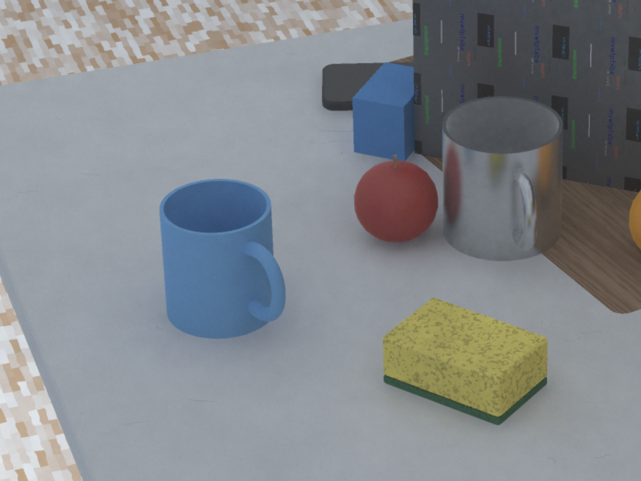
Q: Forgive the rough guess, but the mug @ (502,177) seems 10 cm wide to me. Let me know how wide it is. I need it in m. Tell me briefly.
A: Edge to edge, the mug @ (502,177) spans 0.09 meters.
